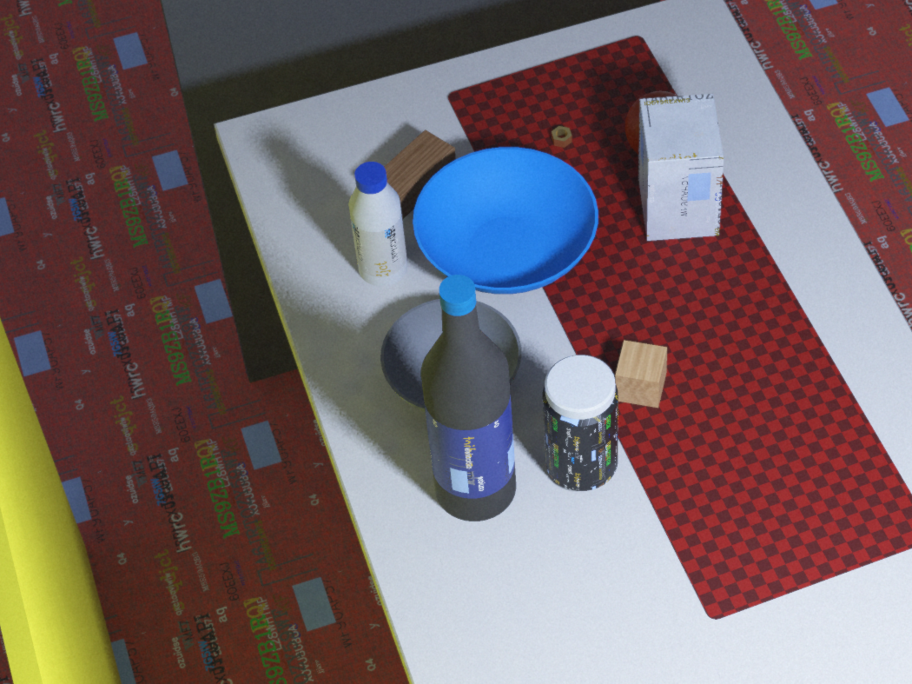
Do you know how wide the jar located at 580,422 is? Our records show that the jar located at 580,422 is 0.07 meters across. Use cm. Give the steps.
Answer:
Real size = 7.0 cm, as given
There's nothing to calculate: the width is 7.0 cm.
